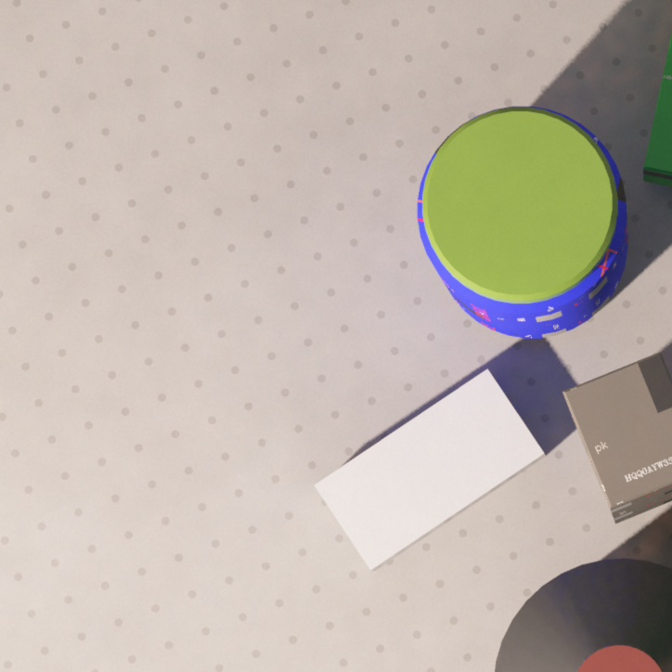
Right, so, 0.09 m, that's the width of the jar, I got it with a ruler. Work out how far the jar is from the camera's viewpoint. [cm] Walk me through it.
True size: about 9.0 cm (as stated)
Endpoints: (418, 221), (626, 221)
Size in the image = 626 - 418 = 208 px
Focal length: about 3180 px
Distance from the camera = focal length * true size / size in the image = 3180 * 9.0 / 208 = 137.6 cm
